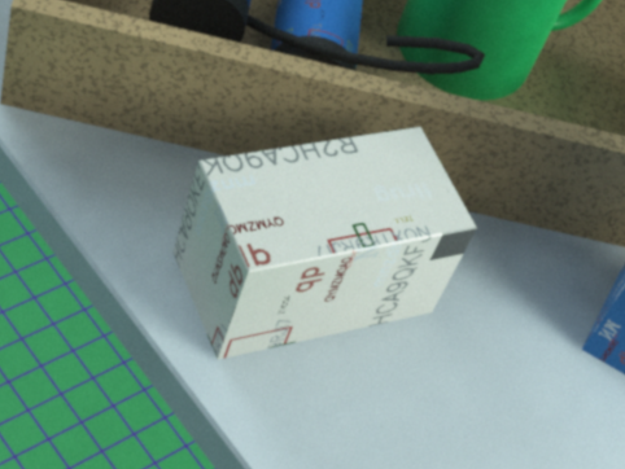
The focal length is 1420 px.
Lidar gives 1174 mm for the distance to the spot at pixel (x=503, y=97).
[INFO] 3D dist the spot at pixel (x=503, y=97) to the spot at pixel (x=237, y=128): 253 mm
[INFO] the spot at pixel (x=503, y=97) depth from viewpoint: 1174 mm
